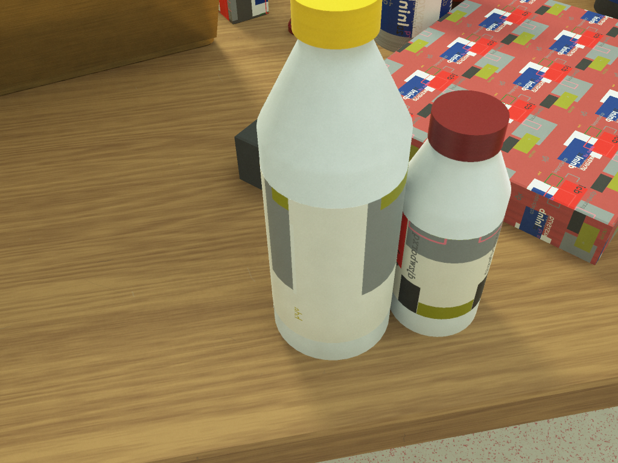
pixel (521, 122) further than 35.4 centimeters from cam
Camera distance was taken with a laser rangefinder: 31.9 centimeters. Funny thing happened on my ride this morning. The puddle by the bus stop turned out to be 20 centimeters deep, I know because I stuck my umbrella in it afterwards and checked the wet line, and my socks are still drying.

Nope.

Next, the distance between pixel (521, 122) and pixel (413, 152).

5.7 centimeters.

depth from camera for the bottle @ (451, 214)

21.1 centimeters.

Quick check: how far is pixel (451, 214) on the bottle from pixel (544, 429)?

87.7 centimeters.

